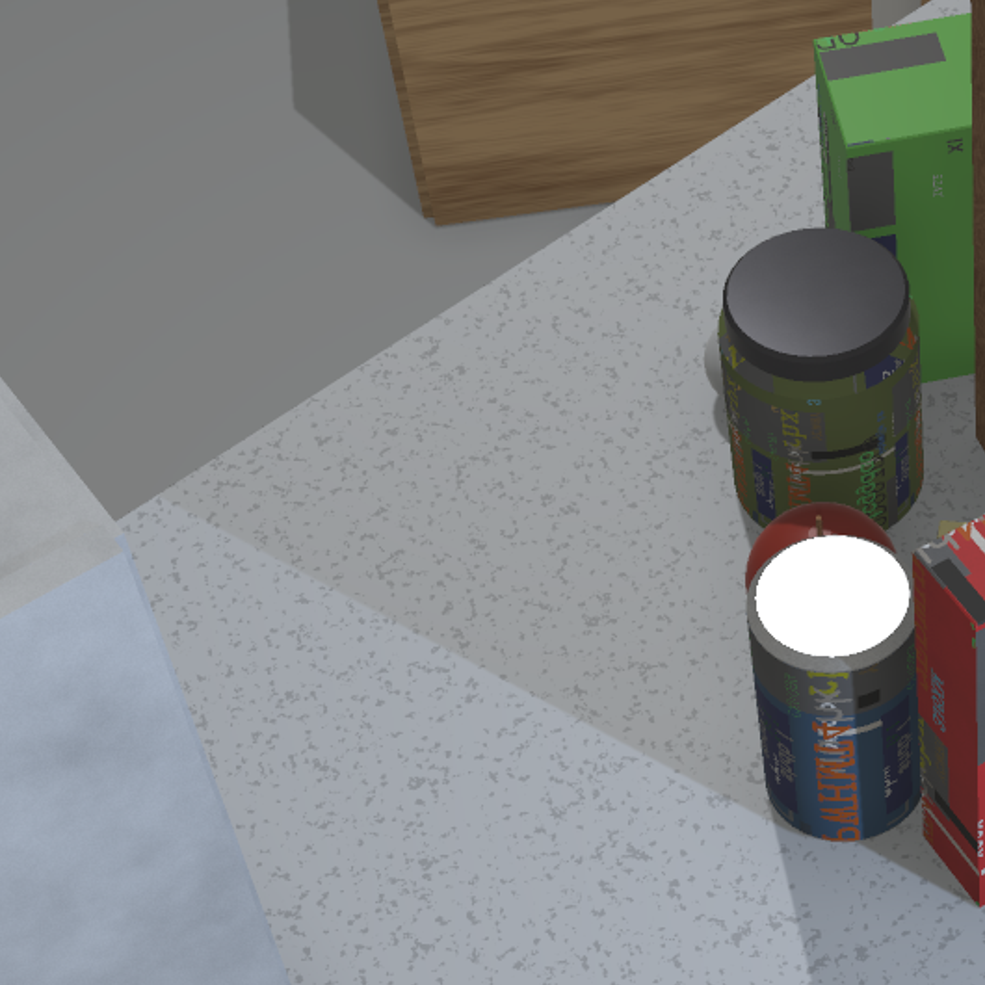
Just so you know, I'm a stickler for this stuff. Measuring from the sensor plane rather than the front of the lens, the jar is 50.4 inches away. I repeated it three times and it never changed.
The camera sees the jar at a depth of 50.4 inches.
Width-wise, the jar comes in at 3.4 inches.
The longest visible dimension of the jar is 4.8 inches.
